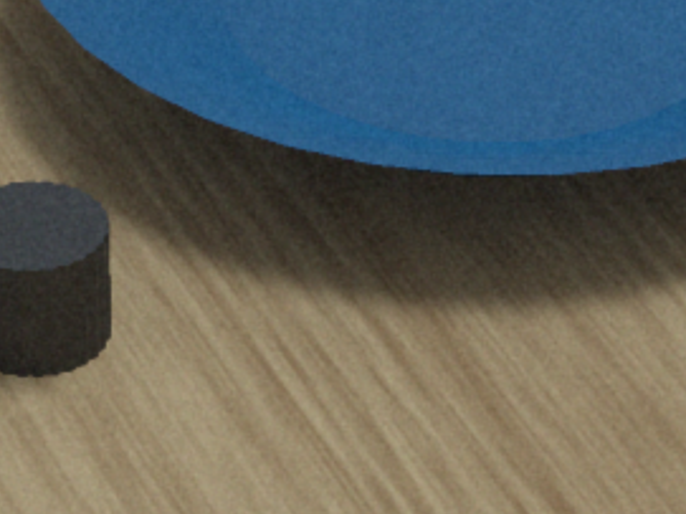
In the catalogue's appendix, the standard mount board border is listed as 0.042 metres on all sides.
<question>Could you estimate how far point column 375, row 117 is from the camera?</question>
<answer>0.538 metres</answer>
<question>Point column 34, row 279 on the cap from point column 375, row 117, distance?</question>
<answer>0.073 metres</answer>
